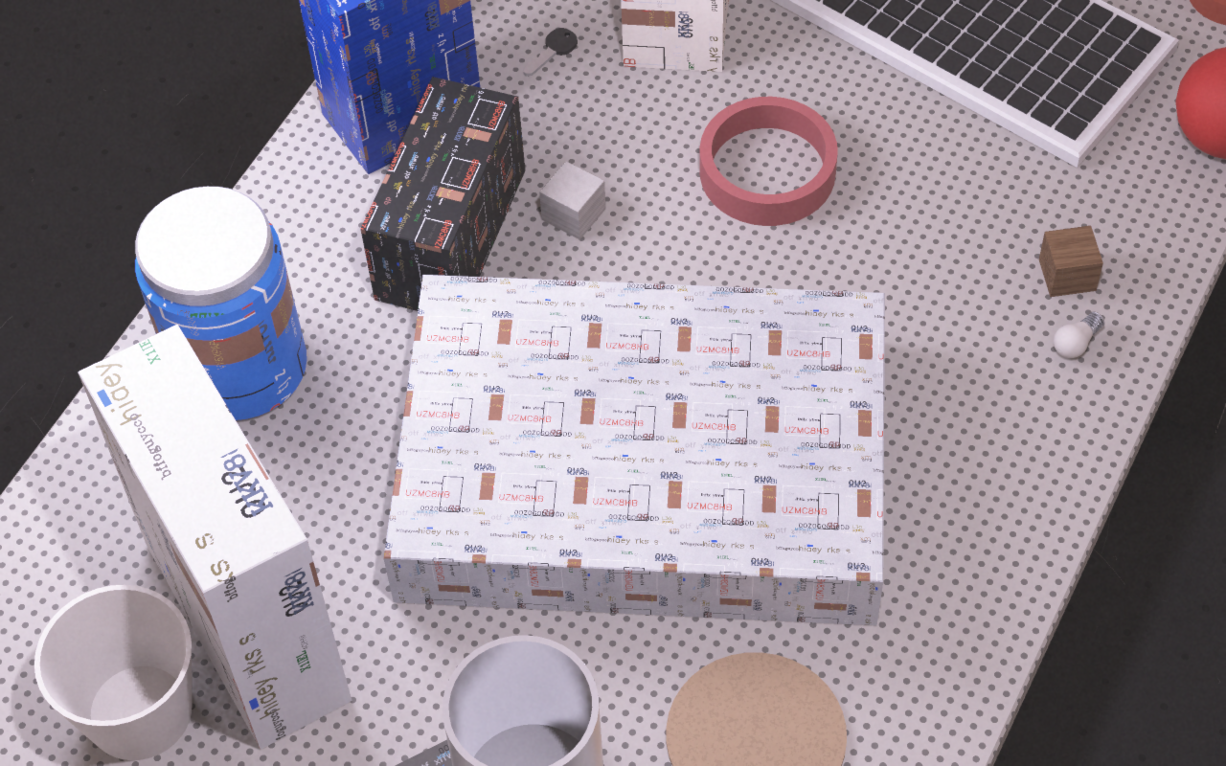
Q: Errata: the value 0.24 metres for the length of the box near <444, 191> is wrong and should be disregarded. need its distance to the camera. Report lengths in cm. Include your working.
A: Actual size ≈ 15.2 cm
Edges: (397, 305), (490, 90)
Size in pixels = √((490 - 397)² + (305 - 90)²) = 234 px
Focal length ≈ 2340 px
Depth = focal length × actual size / size in pixels = 2340 × 15.2 / 234 = 152.0 cm
